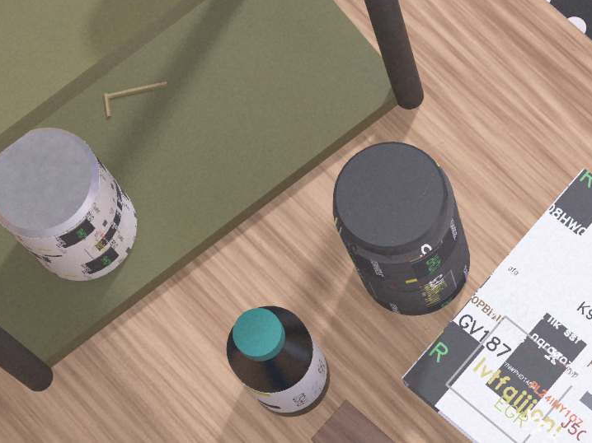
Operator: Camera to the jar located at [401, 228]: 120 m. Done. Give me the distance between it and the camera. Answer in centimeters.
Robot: Roughly 115.3 cm. The 120 m figure must have the wrong number or unit.
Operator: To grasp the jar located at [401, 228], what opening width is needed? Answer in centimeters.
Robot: 7.1 cm
